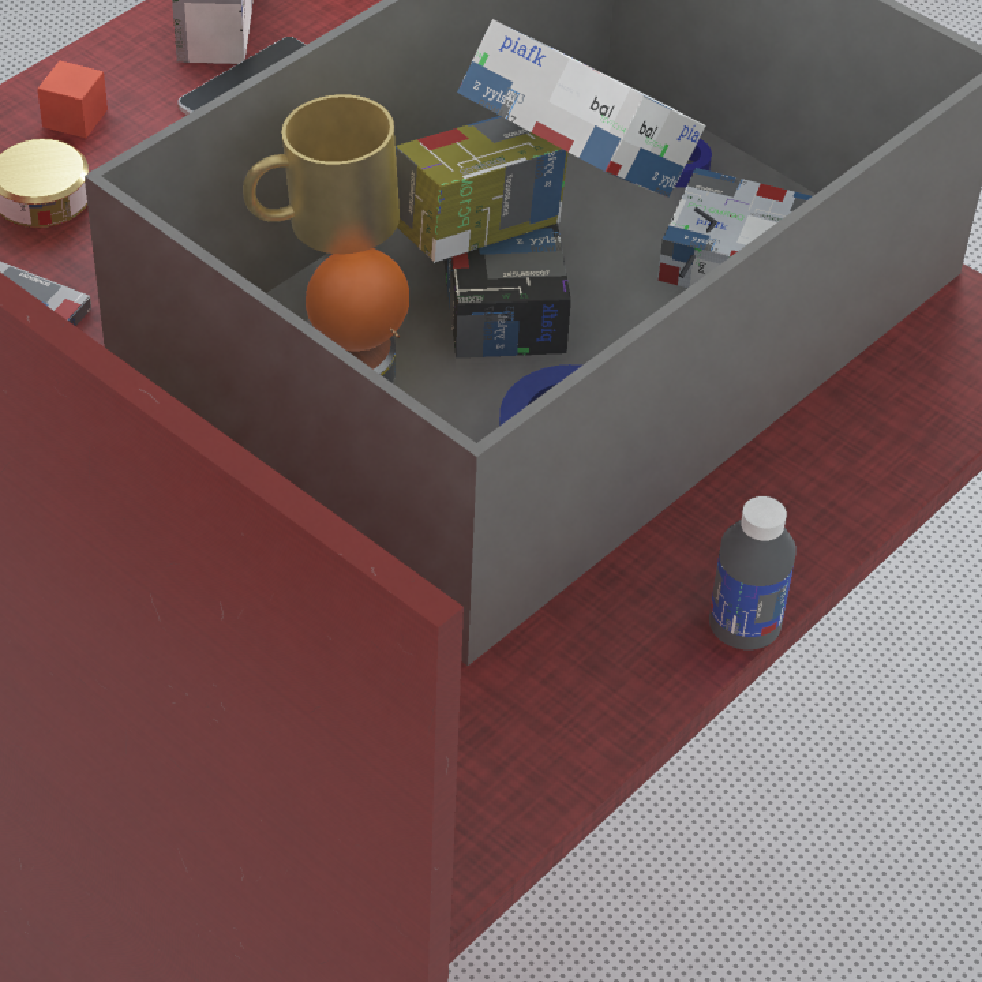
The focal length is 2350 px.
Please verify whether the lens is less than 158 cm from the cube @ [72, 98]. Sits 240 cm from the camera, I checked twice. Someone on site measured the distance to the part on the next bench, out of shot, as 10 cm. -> No
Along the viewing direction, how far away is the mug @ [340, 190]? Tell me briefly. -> Depth: 205 cm.
